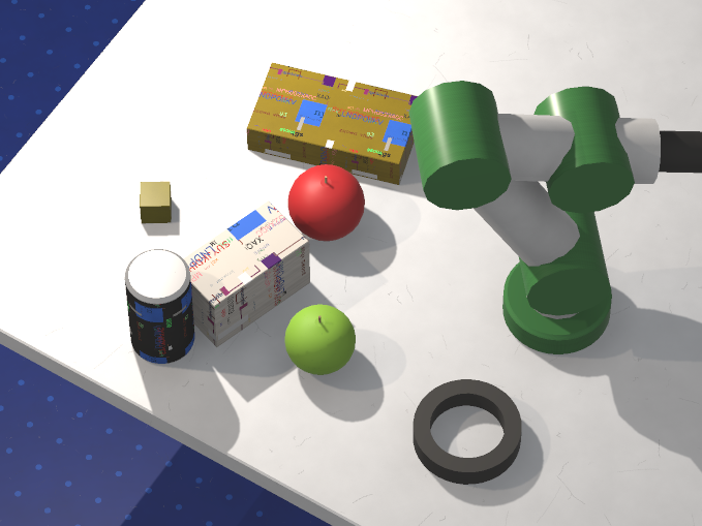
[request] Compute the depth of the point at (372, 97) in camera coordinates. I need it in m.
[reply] Somewhere near 3.84 metres.
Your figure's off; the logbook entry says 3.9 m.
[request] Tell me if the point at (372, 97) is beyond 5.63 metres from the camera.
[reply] No.
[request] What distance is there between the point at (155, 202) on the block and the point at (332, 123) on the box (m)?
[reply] It comes to 0.21 metres.
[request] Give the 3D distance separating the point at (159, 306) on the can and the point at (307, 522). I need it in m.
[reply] Straight line: 0.83 metres.
